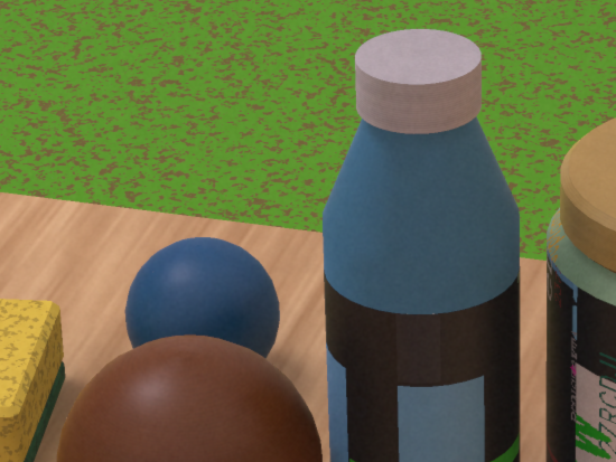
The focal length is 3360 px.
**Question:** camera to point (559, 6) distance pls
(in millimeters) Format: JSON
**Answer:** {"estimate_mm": 2789}

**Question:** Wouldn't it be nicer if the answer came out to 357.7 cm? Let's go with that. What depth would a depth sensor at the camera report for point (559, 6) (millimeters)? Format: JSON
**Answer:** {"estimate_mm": 2789}

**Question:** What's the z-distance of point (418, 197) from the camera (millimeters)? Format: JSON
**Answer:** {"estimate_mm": 795}

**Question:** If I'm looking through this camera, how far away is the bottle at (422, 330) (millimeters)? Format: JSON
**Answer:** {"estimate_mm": 806}

